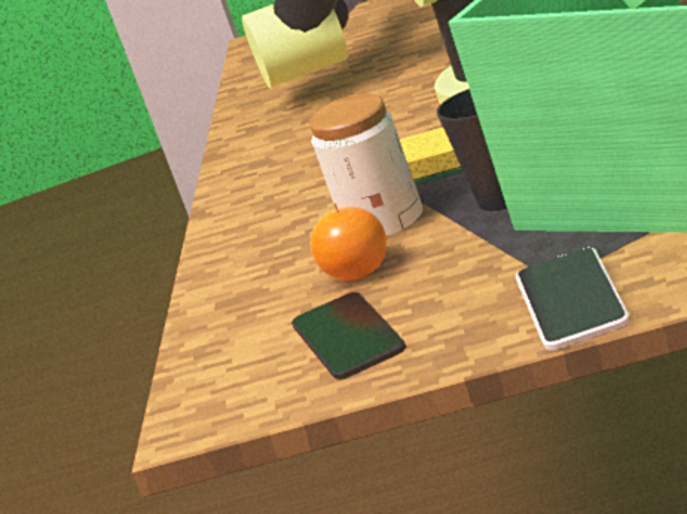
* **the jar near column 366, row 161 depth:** 2.05 m.
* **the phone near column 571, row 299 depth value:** 1.83 m.
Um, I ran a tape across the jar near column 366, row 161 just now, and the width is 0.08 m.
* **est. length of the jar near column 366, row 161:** 0.14 m.
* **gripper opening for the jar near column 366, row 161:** 0.08 m.
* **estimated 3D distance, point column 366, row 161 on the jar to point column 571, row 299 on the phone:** 0.3 m.
